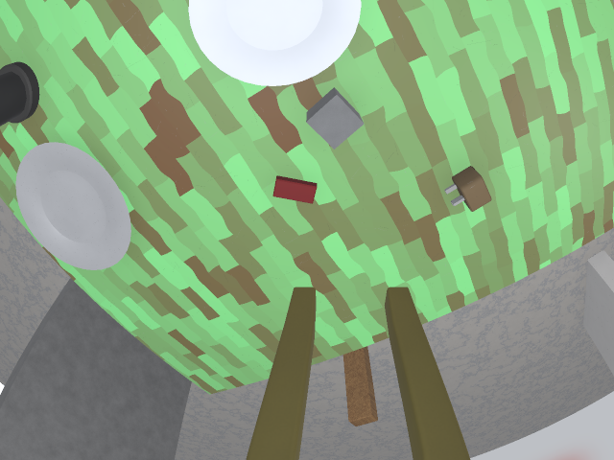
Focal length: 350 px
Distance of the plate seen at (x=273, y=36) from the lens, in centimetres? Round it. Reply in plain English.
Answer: 35 cm.
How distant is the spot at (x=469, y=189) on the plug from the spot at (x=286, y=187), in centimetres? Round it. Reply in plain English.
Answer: About 24 cm apart.
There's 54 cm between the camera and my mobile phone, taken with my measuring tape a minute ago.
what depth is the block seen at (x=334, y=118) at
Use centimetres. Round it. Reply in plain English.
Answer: The block seen at (x=334, y=118) sits about 36 cm away.
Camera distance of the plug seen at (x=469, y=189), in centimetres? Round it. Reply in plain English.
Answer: The camera is 41 cm from the plug seen at (x=469, y=189).
